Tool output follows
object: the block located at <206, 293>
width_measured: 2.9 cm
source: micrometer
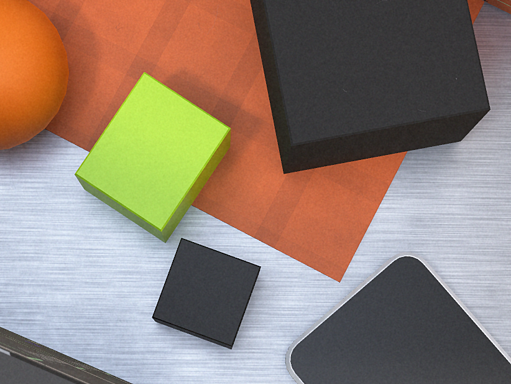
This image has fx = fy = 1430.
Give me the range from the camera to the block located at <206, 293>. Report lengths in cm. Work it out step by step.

True size = 2.9 cm (given)
Opposite edges: (165, 278), (246, 307)
Size in pixels = √((246 - 165)² + (307 - 278)²) = 86 px
Depth = focal length · true size / size in pixels = 1430 · 2.9 / 86 = 48.2 cm
